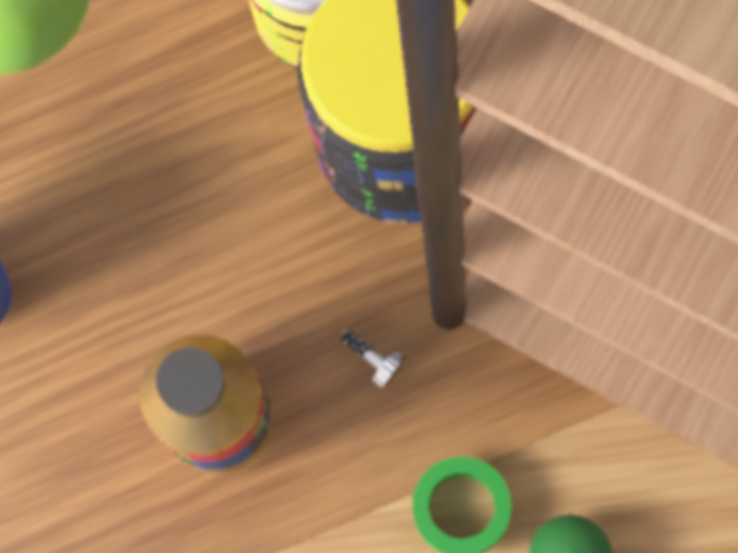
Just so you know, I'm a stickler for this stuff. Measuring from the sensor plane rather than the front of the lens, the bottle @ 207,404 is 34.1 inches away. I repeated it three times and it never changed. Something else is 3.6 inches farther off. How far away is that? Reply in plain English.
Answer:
Going by the figure you gave, it's 37.7 inches.
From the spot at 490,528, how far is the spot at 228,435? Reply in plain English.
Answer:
Straight line: 4.7 inches.
